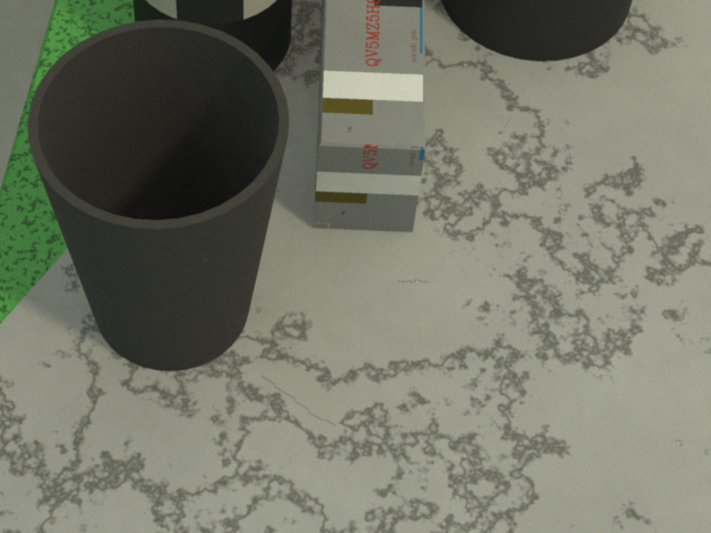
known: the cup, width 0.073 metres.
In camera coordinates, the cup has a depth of 0.566 metres.
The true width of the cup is 0.073 metres.
